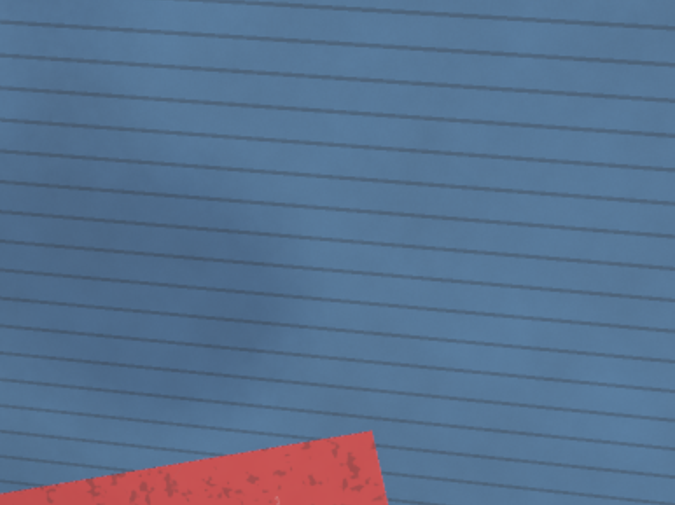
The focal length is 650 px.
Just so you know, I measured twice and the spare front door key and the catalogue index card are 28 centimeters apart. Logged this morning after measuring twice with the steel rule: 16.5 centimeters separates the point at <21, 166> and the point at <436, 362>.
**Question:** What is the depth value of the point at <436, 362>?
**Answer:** 24.3 centimeters

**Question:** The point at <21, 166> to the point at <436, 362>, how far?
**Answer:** 16.5 centimeters

